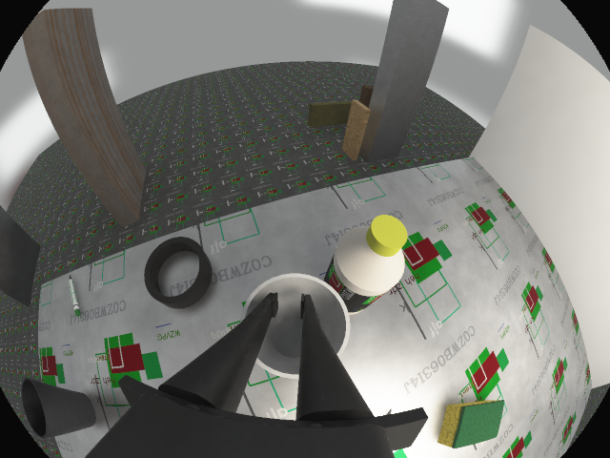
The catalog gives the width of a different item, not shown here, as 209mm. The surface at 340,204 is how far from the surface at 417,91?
about 1341mm

